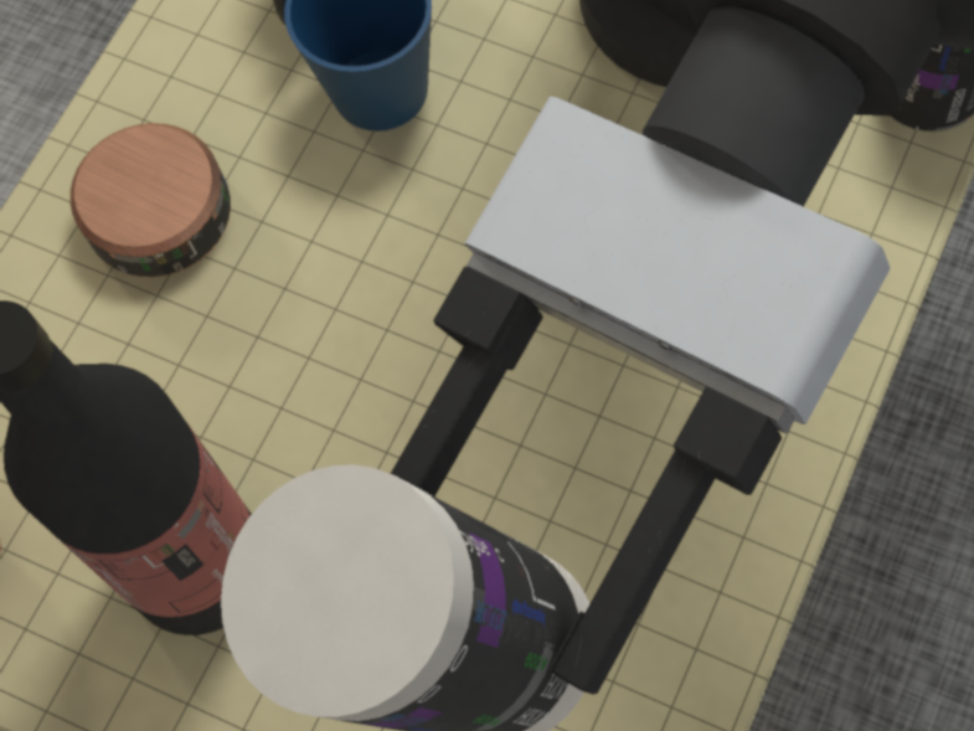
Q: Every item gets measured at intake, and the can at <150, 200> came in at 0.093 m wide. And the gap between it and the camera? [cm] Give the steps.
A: True span ≈ 9.3 cm (from the question)
Opposite edges: (83, 233), (218, 166)
Span in the image = √((218 − 83)² + (233 − 166)²) = 151 px
Focal length ≈ 1690 px
Distance from the camera = focal length × true span ÷ span in the image = 1690 × 9.3 ÷ 151 = 104.1 cm
